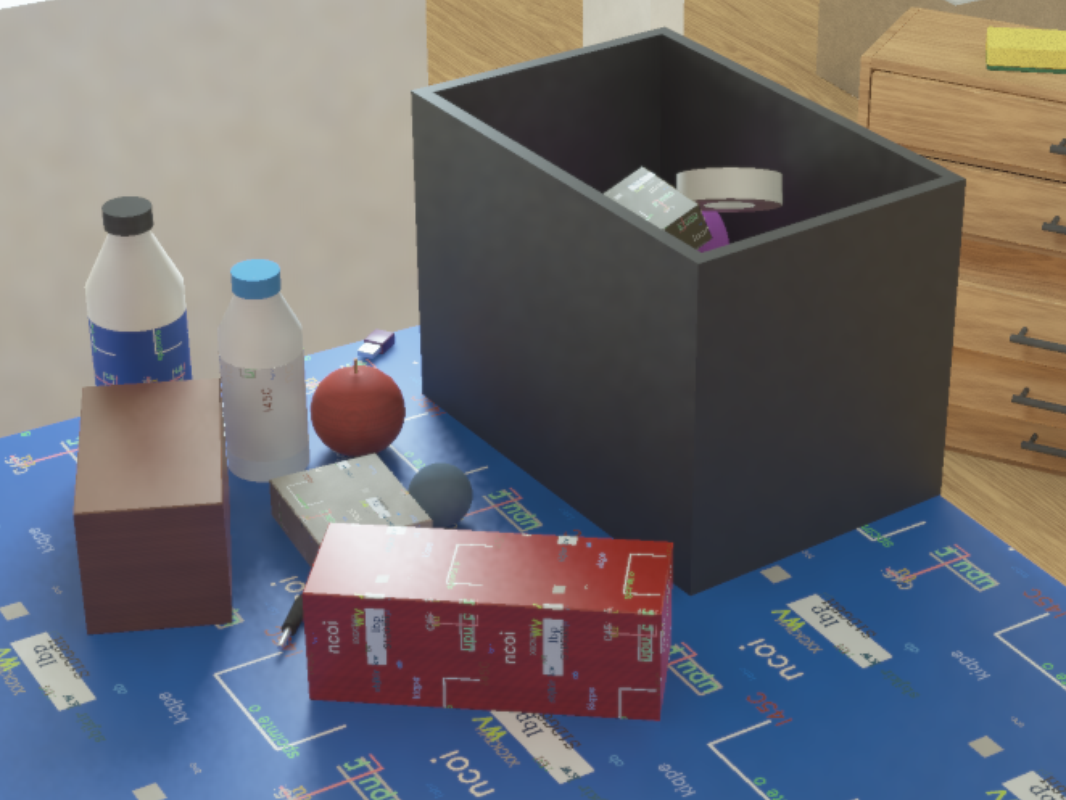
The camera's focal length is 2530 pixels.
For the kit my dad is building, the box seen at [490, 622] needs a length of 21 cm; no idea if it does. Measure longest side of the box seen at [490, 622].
Roughly 20 cm.
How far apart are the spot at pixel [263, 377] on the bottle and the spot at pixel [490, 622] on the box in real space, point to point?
Roughly 29 cm.
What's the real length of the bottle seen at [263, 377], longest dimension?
Roughly 14 cm.
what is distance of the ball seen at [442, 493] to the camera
Roughly 153 cm.
